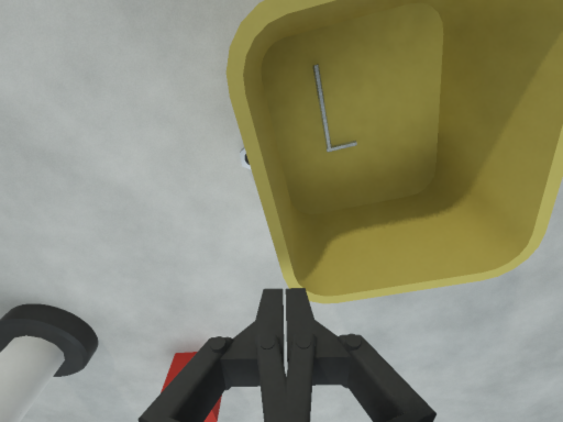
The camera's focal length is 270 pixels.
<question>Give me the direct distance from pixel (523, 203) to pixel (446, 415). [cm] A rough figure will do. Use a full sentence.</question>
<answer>In the real scene, pixel (523, 203) and pixel (446, 415) are separated by 39 centimetres, point to point.</answer>
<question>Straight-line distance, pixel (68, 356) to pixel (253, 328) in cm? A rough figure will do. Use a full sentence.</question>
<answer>Going straight from pixel (68, 356) to pixel (253, 328) covers 28 centimetres.</answer>
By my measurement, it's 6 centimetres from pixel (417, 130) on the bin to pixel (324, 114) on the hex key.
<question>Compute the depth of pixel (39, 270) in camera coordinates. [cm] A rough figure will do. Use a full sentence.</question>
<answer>Pixel (39, 270) has a depth from the camera of 23 centimetres.</answer>
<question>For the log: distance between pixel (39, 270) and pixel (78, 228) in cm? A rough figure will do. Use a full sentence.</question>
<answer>Taking depth into account, pixel (39, 270) and pixel (78, 228) are 7 centimetres apart.</answer>
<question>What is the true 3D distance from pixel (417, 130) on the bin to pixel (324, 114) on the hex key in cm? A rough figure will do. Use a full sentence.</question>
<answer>A string stretched from pixel (417, 130) on the bin to pixel (324, 114) on the hex key would measure 6 centimetres.</answer>
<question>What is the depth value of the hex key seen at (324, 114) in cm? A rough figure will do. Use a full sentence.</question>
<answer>The camera sees the hex key seen at (324, 114) at a depth of 16 centimetres.</answer>
